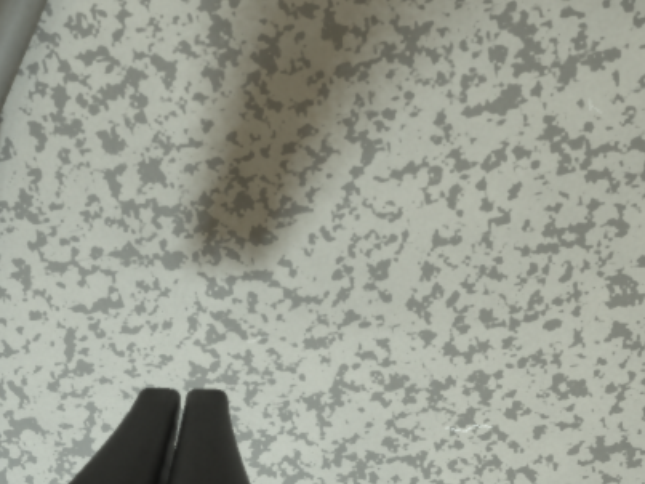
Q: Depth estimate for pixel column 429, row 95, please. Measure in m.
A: Approximately 0.103 meters
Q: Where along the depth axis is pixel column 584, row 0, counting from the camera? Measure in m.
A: Approximately 0.1 meters
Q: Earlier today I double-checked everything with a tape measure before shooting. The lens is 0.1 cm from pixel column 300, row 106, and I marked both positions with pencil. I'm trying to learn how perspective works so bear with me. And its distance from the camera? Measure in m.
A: Roughly 0.102 meters. The 0.1 cm figure must have the wrong number or unit.
